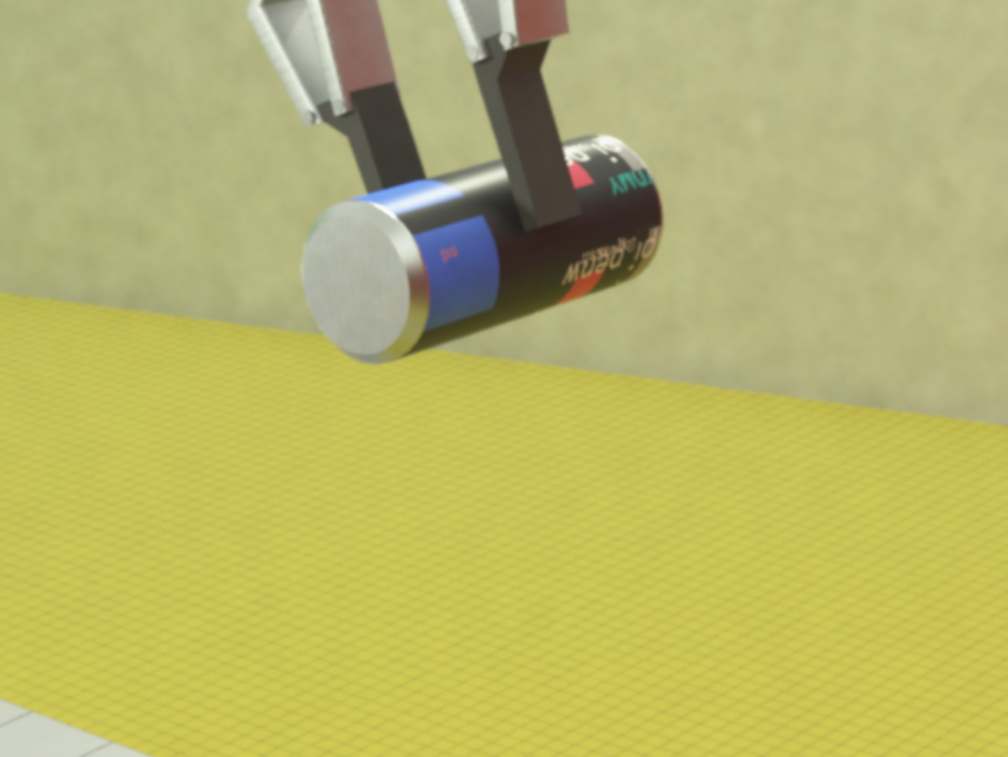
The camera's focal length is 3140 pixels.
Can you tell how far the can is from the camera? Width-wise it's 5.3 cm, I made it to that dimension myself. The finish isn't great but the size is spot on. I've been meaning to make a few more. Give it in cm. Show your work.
True span = 5.3 cm (as stated)
Edges: (462, 170), (504, 324)
Span in pixels = √((504 - 462)² + (324 - 170)²) = 160 px
Distance = focal length × true span / span in pixels = 3140 × 5.3 / 160 = 104.0 cm
